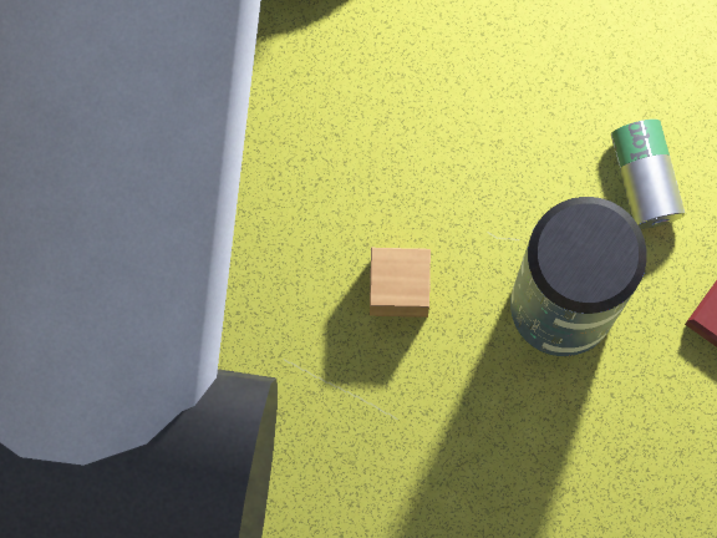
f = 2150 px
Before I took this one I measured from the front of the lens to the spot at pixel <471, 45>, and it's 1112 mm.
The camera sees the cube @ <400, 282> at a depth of 1059 mm.
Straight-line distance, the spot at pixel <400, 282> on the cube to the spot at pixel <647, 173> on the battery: 135 mm.
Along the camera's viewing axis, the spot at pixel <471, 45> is 1112 mm out.
